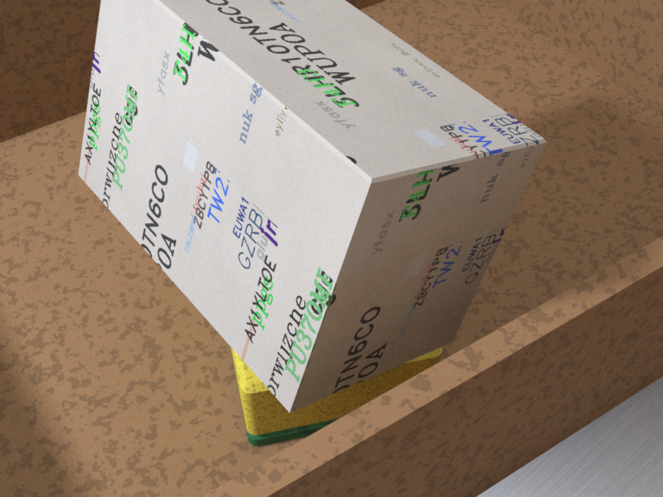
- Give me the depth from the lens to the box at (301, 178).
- approx. 22 centimetres
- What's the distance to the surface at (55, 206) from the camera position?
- approx. 38 centimetres
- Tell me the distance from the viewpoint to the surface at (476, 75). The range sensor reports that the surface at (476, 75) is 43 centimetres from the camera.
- 43 centimetres
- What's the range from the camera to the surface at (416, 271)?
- approx. 24 centimetres
